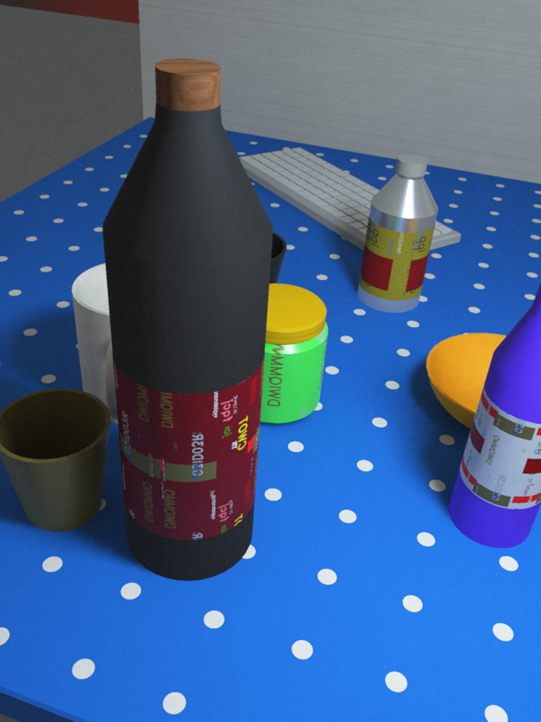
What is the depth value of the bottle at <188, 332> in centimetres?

35.9

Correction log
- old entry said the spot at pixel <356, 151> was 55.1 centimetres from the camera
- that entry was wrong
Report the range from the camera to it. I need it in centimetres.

118.9

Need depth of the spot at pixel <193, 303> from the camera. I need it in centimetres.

34.9

